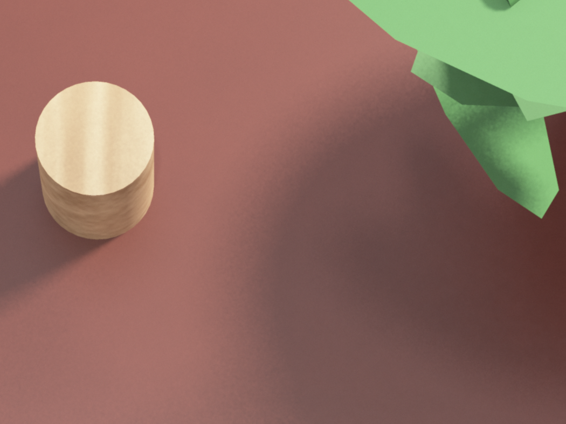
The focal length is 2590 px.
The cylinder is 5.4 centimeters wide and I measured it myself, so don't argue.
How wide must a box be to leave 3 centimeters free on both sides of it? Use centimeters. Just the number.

11.4

